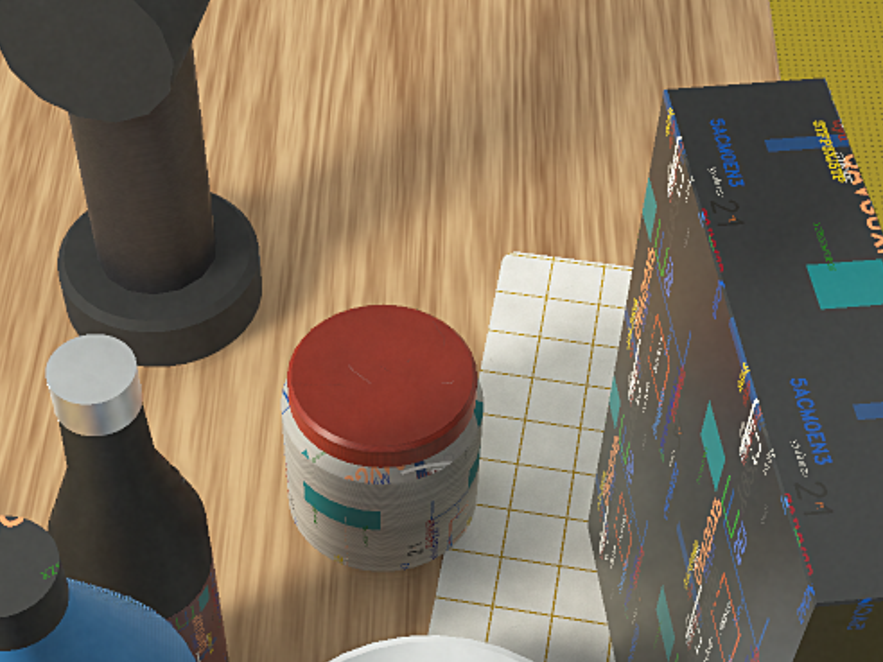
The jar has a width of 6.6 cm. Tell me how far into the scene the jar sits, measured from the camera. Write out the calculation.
Real size: about 6.6 cm (as stated)
Endpoints: (284, 438), (480, 438)
Size in the image = 480 - 284 = 196 px
Focal length: about 1660 px
Distance = focal length * real size / size in the image = 1660 * 6.6 / 196 = 55.9 cm
